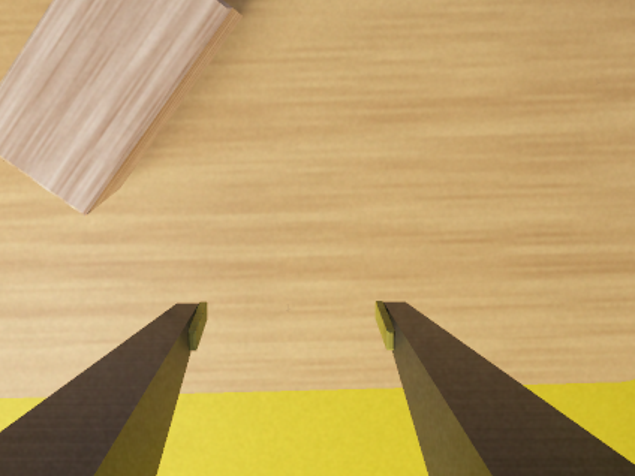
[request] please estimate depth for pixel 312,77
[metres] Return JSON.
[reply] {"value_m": 0.24}
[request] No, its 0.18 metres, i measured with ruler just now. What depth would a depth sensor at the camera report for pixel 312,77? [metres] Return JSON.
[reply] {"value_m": 0.18}
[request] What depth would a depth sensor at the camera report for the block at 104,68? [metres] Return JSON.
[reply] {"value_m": 0.14}
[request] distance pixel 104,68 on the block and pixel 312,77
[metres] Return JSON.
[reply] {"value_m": 0.06}
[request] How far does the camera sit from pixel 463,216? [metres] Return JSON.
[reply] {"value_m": 0.2}
